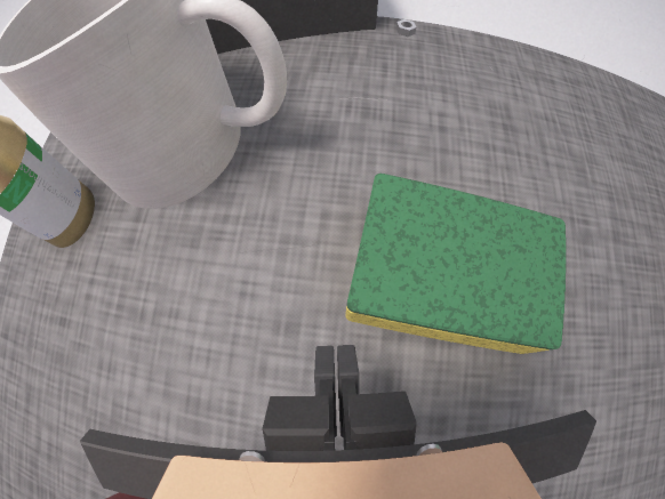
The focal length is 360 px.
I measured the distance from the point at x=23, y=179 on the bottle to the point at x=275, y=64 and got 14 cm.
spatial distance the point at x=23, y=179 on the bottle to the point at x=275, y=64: 14 cm
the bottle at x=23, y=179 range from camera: 13 cm
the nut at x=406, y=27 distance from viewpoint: 23 cm
